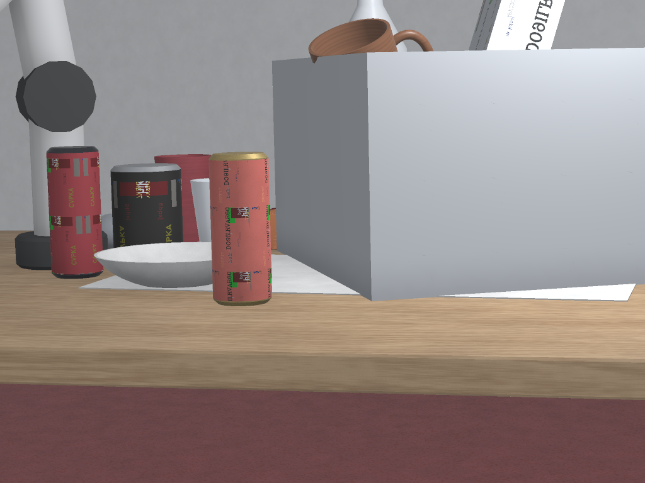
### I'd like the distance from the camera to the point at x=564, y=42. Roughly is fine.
5.1 m

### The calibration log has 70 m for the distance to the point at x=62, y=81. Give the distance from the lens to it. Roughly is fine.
About 1.5 m, going by the photo. Is 70 m a typo?

